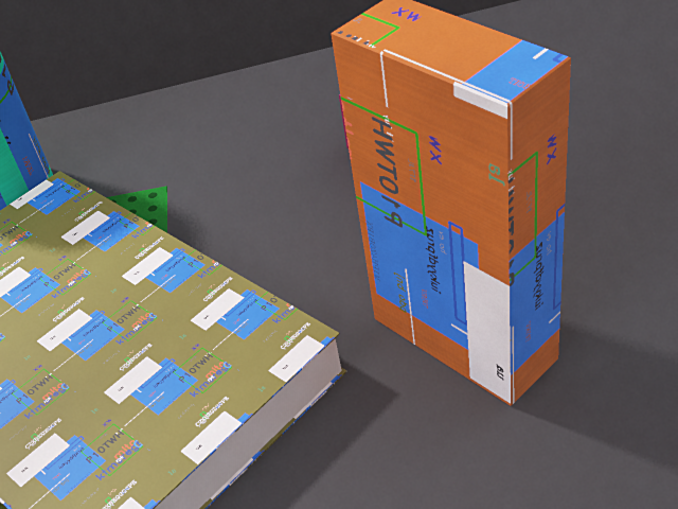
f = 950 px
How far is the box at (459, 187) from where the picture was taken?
37.4 cm

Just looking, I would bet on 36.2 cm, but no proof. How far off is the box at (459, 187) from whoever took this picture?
37.4 cm

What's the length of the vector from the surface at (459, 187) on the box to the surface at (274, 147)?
25.8 cm

